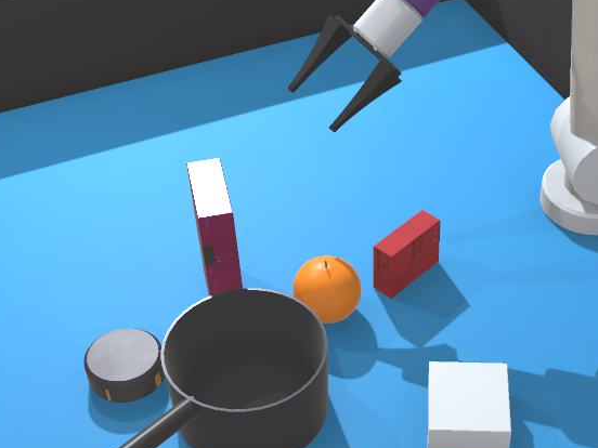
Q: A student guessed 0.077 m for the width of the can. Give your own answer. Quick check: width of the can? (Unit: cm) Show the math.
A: Depth ≈ 118.6 cm
Endpoints: (84, 369), (161, 361)
Size in pixels = √((161 - 84)² + (369 - 361)²) = 77 px
Focal length ≈ 1100 px
Physical size = depth · size in pixels / focal length = 118.6 · 77 / 1100 = 8.3 cm
